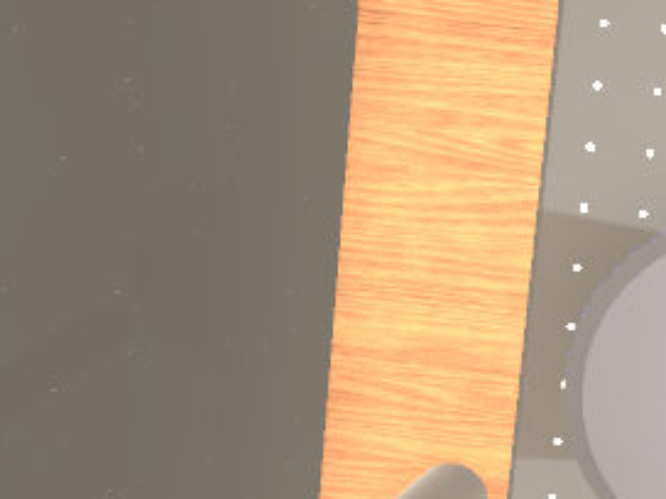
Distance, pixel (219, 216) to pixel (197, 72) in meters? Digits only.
0.113
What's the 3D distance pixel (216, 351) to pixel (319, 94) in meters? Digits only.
0.308
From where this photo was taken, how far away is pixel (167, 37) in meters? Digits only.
0.659
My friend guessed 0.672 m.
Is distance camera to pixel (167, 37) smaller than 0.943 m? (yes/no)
Yes.
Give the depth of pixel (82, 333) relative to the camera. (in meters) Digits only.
0.587
